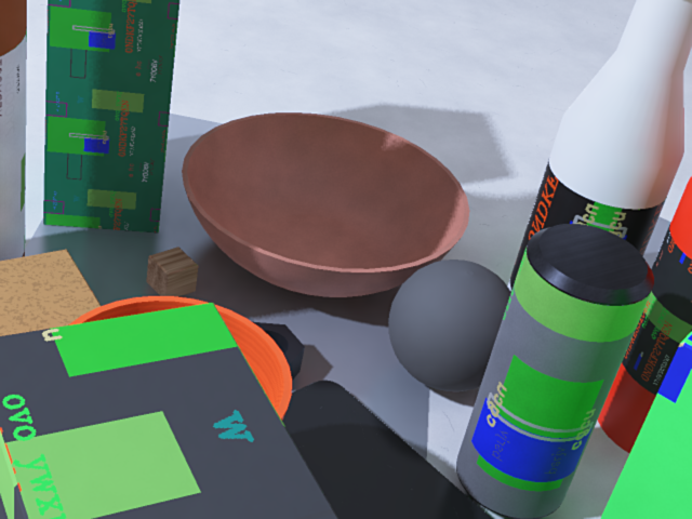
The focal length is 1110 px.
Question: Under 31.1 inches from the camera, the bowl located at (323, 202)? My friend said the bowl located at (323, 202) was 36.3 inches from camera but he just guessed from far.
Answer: Yep.

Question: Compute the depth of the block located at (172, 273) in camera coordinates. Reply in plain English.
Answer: The camera sees the block located at (172, 273) at a depth of 22.9 inches.

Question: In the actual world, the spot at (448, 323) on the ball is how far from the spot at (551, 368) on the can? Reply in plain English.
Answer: The segment joining the spot at (448, 323) on the ball and the spot at (551, 368) on the can has a length of 3.4 inches.

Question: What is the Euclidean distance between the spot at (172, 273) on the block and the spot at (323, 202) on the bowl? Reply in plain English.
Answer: From the spot at (172, 273) on the block to the spot at (323, 202) on the bowl it is 5.3 inches.

